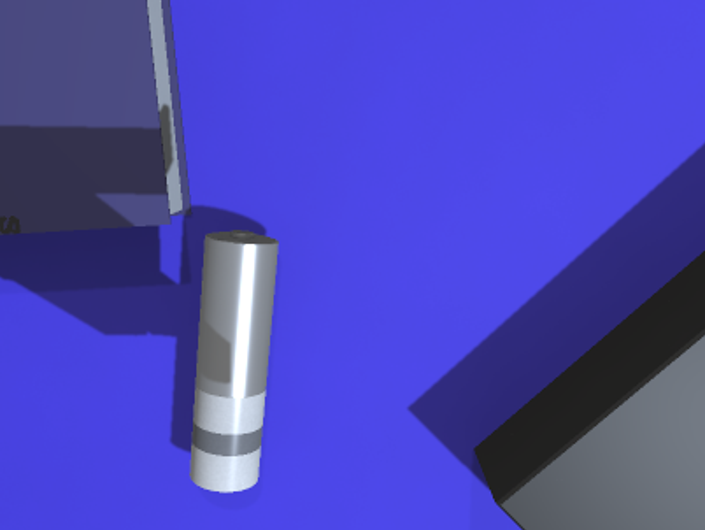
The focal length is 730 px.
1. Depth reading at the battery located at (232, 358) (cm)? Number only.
17.8
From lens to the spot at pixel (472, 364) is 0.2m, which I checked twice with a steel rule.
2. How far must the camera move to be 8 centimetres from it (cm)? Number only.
12
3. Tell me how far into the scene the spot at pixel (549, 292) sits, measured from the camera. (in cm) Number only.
19.7
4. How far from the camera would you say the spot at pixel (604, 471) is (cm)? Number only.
17
